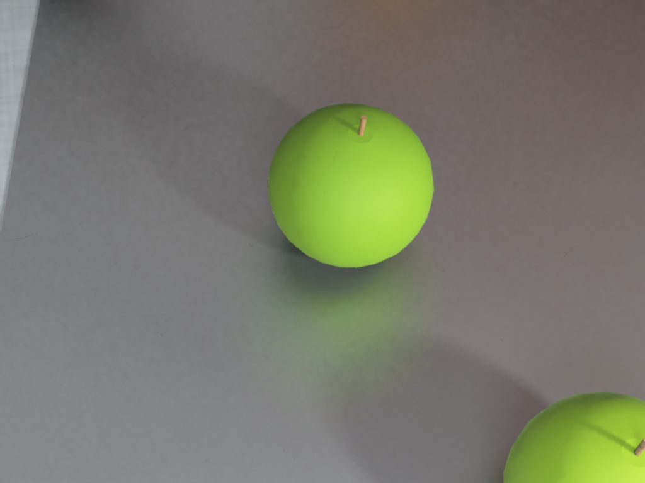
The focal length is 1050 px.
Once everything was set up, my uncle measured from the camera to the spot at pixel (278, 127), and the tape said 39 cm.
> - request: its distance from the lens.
39 cm
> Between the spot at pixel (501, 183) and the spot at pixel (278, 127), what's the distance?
about 8.4 cm
